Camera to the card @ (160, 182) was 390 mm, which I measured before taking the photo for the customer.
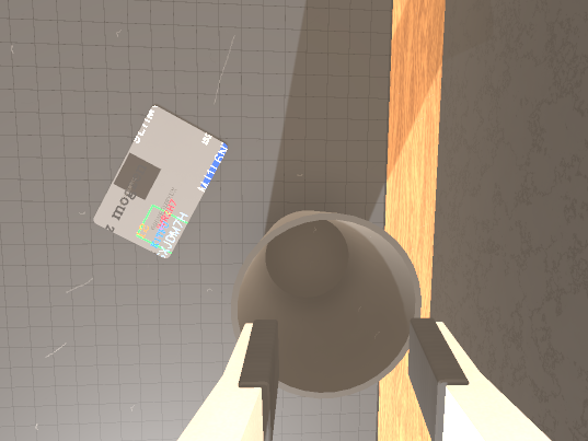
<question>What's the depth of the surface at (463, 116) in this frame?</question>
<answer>About 1301 mm.</answer>
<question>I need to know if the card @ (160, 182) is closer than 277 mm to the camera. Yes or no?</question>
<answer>No.</answer>
